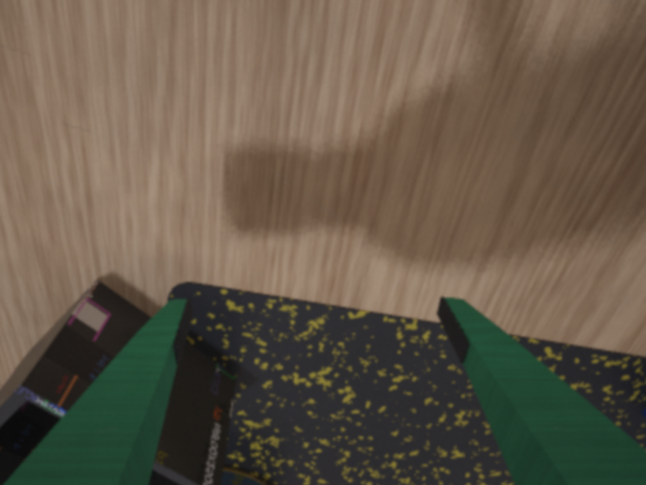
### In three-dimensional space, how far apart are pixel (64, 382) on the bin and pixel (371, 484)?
about 22 centimetres

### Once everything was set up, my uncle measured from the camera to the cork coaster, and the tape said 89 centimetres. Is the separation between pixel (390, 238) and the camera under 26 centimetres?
yes

